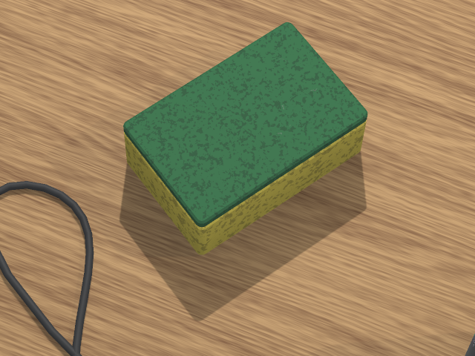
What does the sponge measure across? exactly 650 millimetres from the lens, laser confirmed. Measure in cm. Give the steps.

Distance from the camera = 65.0 cm (given)
Endpoints: (204, 73), (288, 199)
Span in the image = sqrt((288 - 204)^2 + (199 - 73)^2) = 151 px
Focal length: about 1580 px
True span = distance from the camera * span in the image / focal length = 65.0 * 151 / 1580 = 6.2 cm
